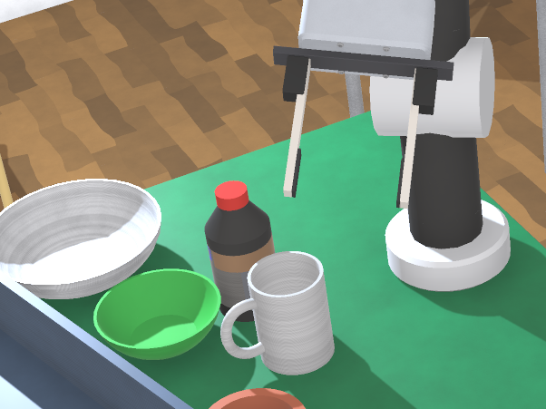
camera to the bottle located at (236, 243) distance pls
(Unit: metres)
1.53 m.
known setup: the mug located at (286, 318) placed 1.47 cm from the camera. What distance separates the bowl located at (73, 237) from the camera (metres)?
1.73 m.
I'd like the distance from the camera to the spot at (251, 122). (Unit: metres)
3.44 m.
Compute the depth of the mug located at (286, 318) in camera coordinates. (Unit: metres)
It looks closer to 1.47 m, so I'd double-check that 1.47 cm.
